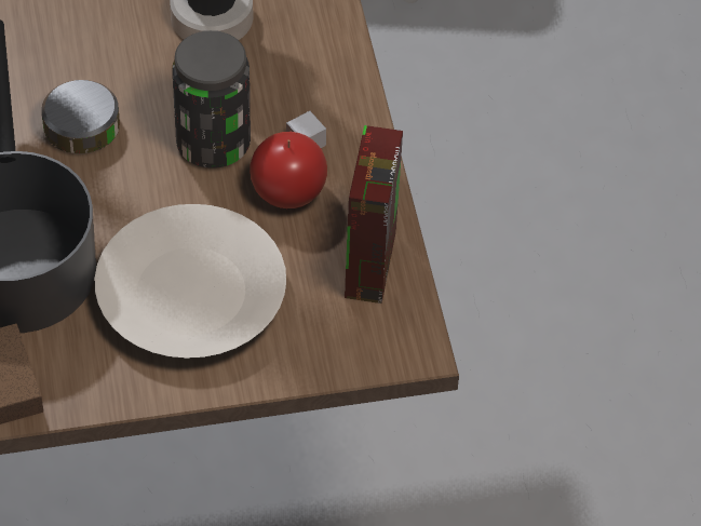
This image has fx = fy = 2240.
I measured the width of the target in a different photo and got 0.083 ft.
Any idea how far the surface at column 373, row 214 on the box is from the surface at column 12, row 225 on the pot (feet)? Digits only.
1.4
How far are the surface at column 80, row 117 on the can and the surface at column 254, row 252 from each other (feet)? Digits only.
0.8
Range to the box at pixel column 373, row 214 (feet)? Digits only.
7.3
